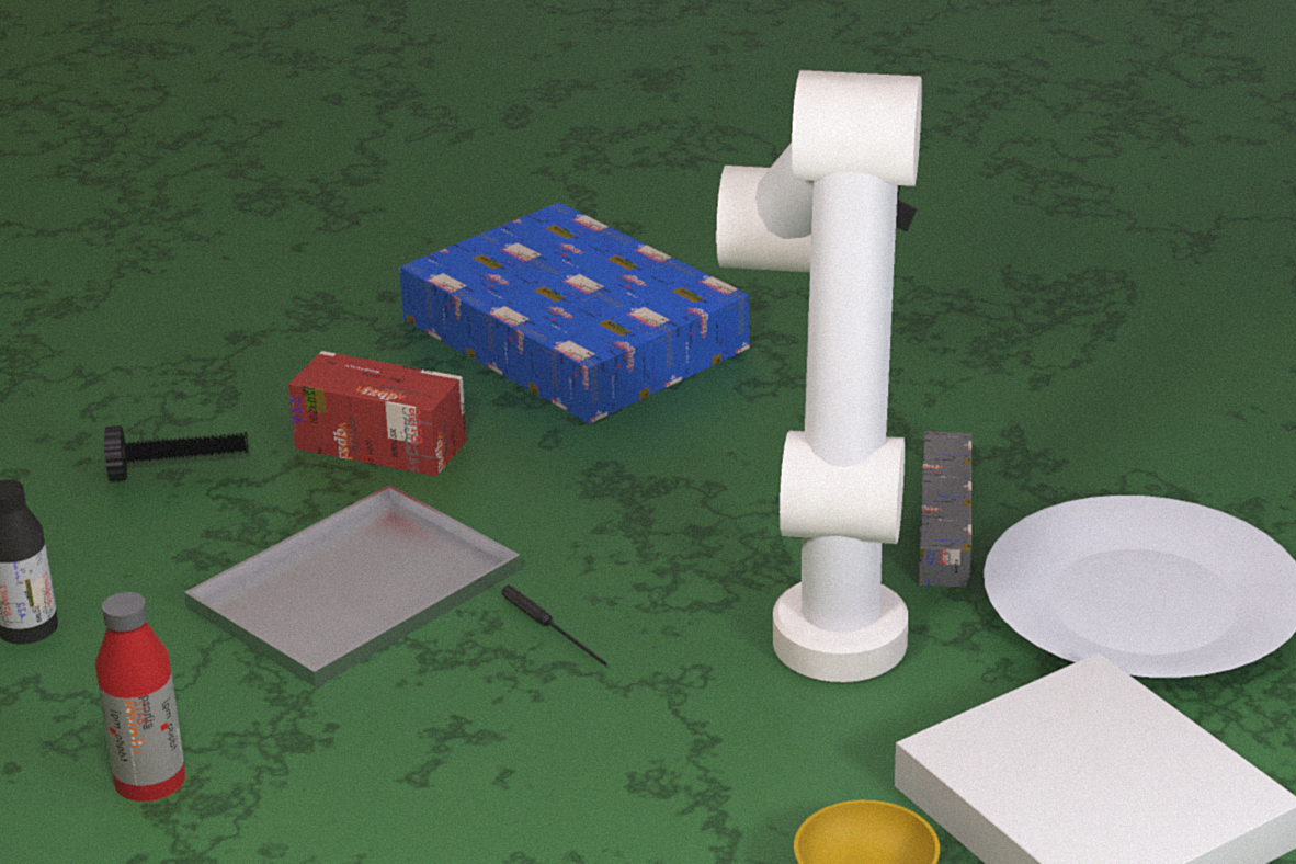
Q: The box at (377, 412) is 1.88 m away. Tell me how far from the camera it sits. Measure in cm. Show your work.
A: Distance = 188.0 cm (from the question)
So the depth is 188.0 cm.
